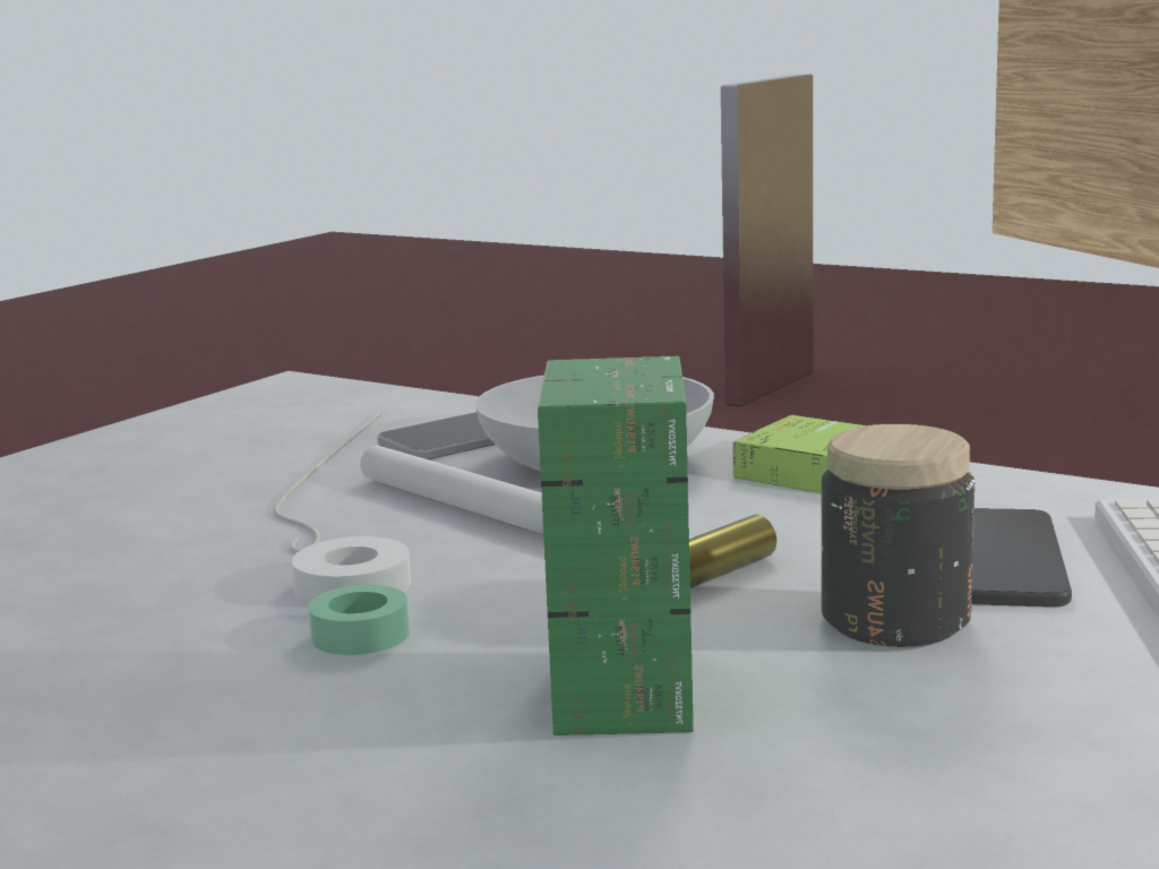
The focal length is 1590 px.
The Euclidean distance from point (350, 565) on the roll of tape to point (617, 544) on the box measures 25.3 centimetres.
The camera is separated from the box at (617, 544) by 70.8 centimetres.
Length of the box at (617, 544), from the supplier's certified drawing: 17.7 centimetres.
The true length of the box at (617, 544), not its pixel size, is 17.7 centimetres.
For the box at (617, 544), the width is 6.4 centimetres.
